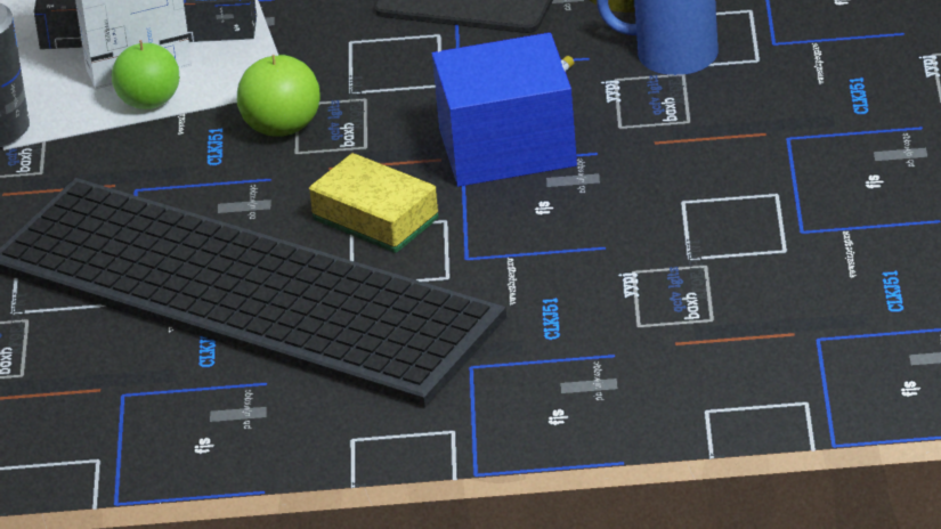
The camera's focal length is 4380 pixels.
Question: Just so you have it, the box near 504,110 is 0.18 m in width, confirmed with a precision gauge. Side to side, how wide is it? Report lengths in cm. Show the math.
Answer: Actual span = 18.0 cm (as stated)
There's nothing to calculate: the width is 18.0 cm.
